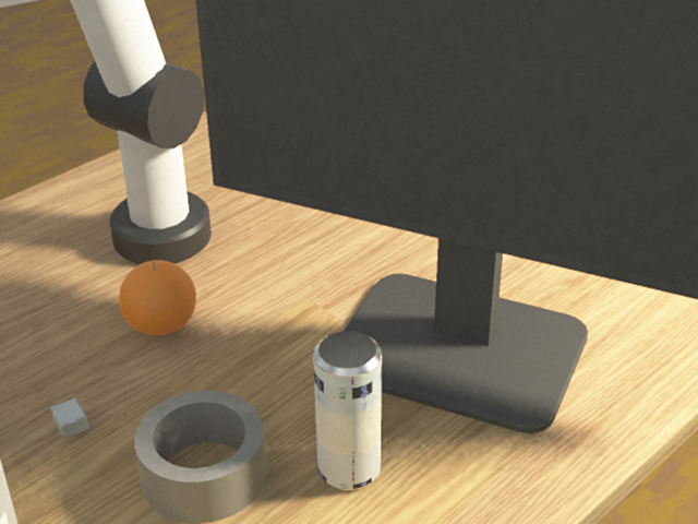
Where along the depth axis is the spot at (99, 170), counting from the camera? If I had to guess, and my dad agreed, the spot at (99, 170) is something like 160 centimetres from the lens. 135 centimetres
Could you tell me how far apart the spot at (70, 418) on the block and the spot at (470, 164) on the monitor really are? 41.2 centimetres
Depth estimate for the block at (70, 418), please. 98.1 centimetres
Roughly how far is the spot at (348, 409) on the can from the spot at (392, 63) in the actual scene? 28.5 centimetres
